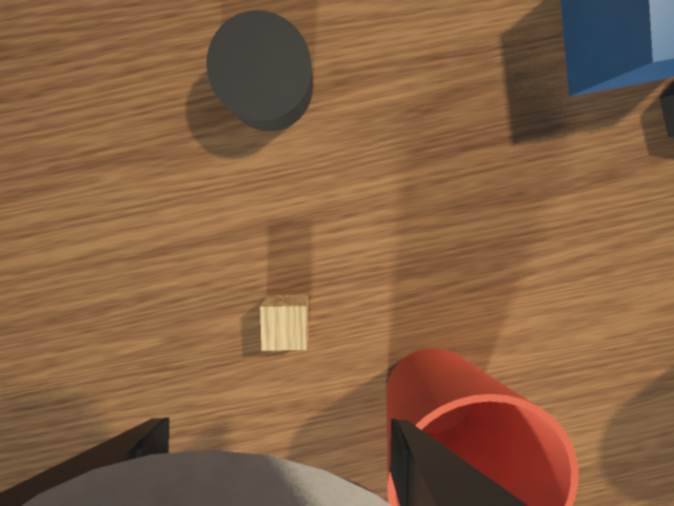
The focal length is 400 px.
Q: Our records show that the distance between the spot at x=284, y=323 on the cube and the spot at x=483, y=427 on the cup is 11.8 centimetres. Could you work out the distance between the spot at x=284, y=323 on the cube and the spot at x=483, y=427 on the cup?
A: 11.8 centimetres.
